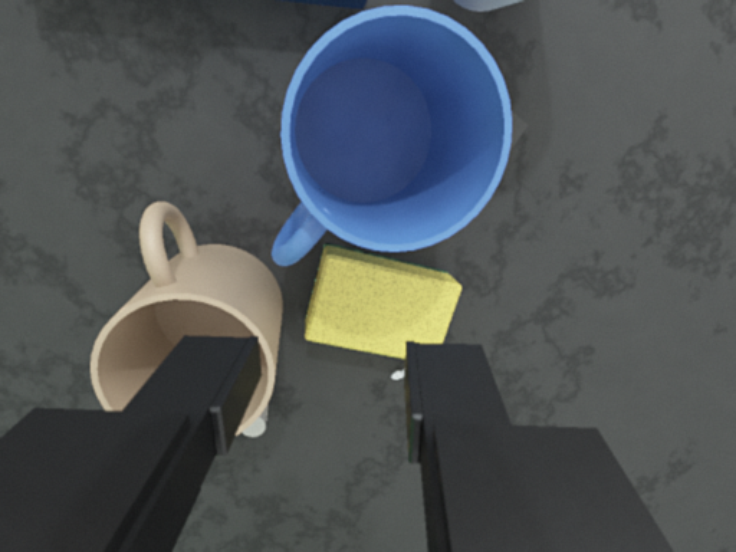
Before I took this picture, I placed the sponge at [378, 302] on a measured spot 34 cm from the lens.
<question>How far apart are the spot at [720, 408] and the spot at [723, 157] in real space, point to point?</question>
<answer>Straight line: 26.3 cm.</answer>
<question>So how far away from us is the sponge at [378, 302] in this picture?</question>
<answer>The depth is 34 cm.</answer>
